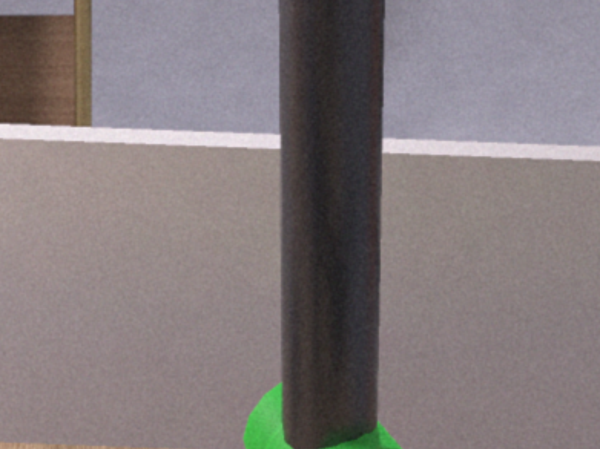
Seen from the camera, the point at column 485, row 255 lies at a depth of 2.73 m.
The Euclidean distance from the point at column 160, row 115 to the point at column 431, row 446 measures 1.75 m.
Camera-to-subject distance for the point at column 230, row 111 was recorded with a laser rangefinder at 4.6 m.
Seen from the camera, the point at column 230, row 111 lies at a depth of 4.6 m.
